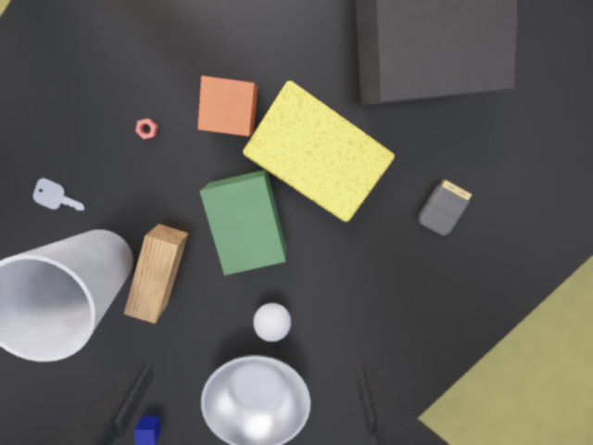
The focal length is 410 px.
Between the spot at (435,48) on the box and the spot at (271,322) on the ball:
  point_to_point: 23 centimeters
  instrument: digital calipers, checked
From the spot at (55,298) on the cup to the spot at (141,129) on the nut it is 15 centimeters.
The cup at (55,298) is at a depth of 32 centimeters.
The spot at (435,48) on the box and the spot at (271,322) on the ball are 23 centimeters apart.
